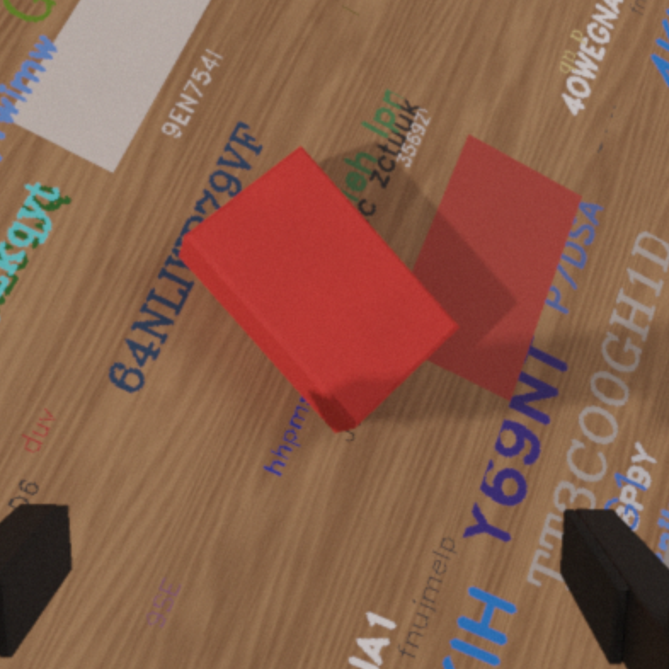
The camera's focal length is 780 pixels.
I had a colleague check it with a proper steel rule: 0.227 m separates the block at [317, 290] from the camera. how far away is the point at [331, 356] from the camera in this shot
It's 0.224 m away.
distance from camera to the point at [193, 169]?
The depth is 0.249 m.
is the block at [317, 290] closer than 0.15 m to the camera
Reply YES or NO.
NO
